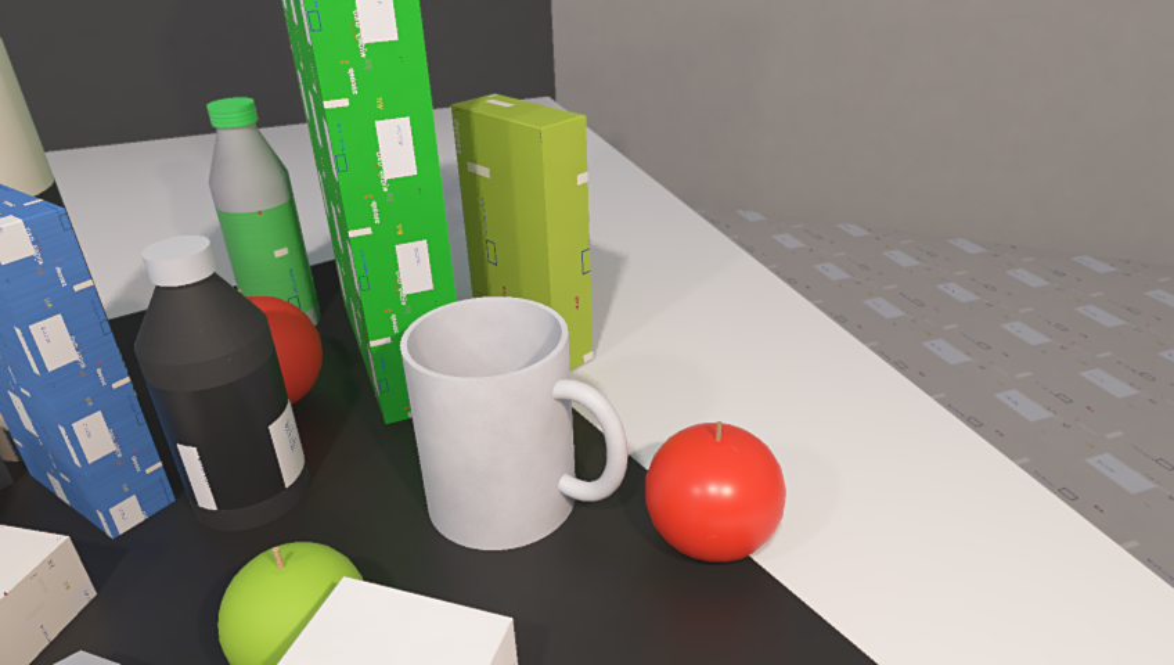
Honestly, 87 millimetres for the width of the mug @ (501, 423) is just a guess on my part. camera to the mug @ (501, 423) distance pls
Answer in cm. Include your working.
True size ≈ 9.8 cm
Opposite edges: (415, 436), (609, 403)
Size in pixels = √((609 - 415)² + (436 - 403)²) = 197 px
Focal length ≈ 790 px
Depth = focal length × true size / size in pixels = 790 × 9.8 / 197 = 39.3 cm
